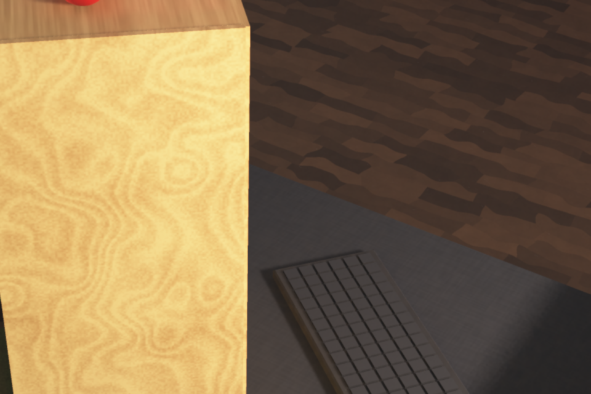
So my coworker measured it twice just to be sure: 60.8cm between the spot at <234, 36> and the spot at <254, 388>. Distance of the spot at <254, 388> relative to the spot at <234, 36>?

60.8cm.

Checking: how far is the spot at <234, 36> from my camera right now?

~115.3cm.

